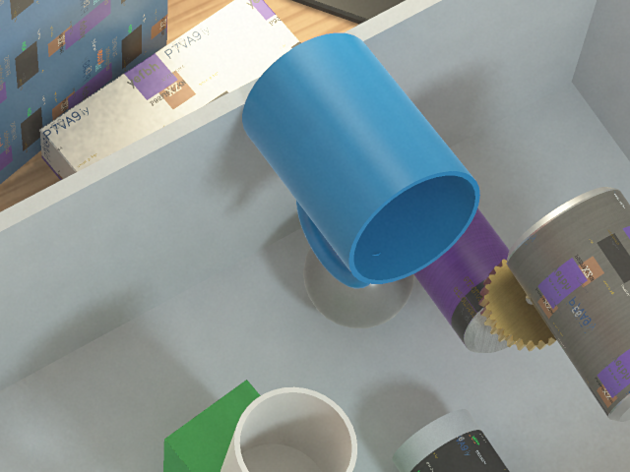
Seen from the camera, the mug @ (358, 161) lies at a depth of 143 centimetres.
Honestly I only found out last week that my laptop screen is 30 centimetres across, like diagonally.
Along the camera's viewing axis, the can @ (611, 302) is 146 centimetres out.
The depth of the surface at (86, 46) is 164 centimetres.
